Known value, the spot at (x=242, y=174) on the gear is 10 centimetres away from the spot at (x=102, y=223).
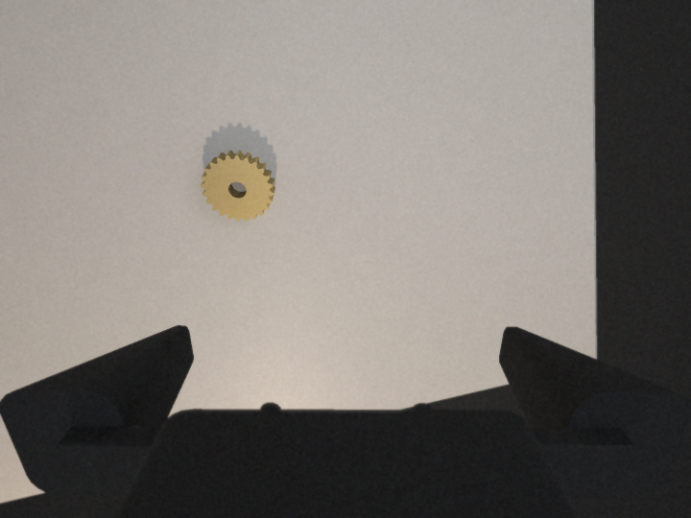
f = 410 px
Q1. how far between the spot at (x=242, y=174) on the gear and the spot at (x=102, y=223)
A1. 10 centimetres

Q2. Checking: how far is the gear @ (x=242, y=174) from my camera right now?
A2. 23.1 centimetres

